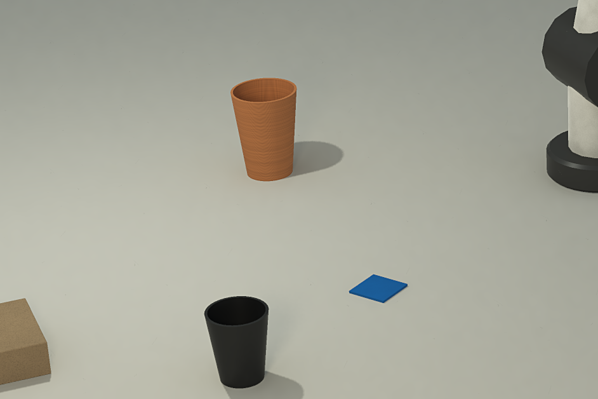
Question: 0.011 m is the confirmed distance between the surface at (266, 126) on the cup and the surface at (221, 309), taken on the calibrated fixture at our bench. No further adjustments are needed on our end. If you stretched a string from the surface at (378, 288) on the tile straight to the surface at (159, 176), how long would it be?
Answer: approximately 0.43 m

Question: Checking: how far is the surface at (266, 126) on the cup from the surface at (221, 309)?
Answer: 0.011 m can't be right. It looks like about 0.45 m.

